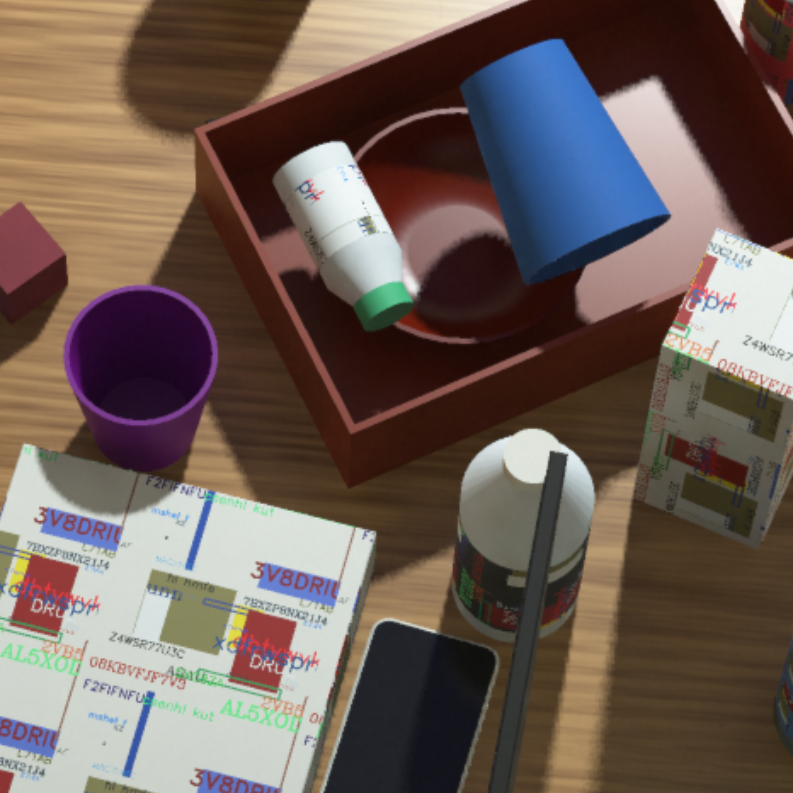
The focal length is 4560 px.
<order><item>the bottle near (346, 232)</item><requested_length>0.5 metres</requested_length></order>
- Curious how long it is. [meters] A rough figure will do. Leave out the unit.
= 0.1
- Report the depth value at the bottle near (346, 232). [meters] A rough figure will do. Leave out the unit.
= 2.5
